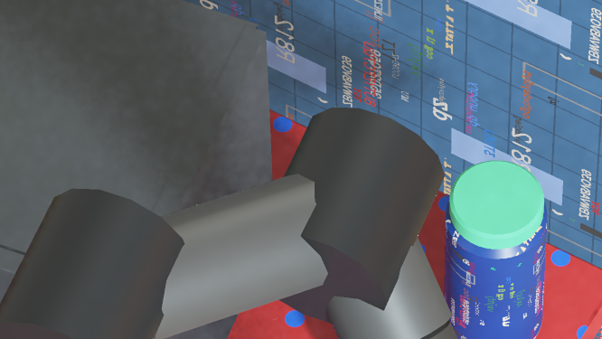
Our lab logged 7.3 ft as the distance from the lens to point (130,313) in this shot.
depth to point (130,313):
7.3 ft
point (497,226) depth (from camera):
8.8 ft
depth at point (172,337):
8.7 ft
